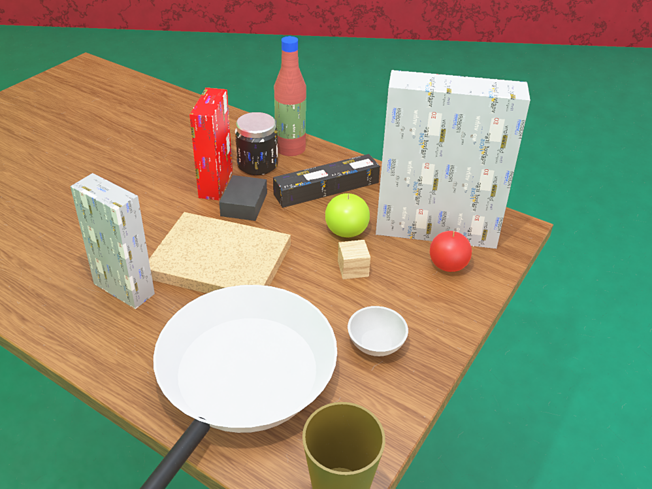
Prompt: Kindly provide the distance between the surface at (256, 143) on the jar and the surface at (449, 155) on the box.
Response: about 37.3 cm

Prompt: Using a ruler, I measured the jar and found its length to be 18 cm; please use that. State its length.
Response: 18 cm

